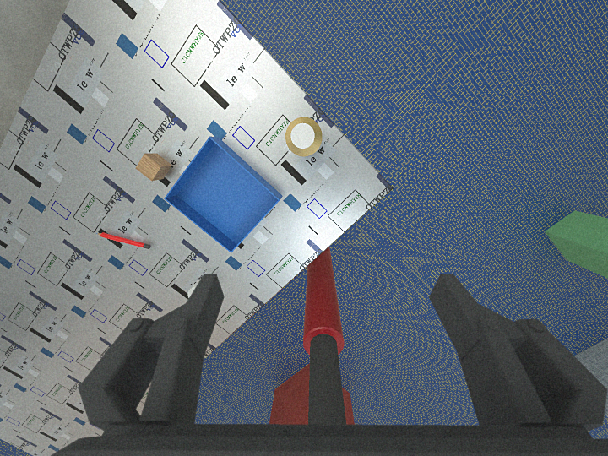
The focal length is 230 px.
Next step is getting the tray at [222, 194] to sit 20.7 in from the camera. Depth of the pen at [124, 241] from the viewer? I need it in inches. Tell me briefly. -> The pen at [124, 241] sits 18.2 in from the camera.
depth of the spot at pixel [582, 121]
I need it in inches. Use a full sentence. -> The camera sees the spot at pixel [582, 121] at a depth of 39.5 in.
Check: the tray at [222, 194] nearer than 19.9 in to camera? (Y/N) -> Y
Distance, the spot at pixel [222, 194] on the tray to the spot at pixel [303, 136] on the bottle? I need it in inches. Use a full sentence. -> Measured in 3D, the distance from the spot at pixel [222, 194] on the tray to the spot at pixel [303, 136] on the bottle is 8.2 in.
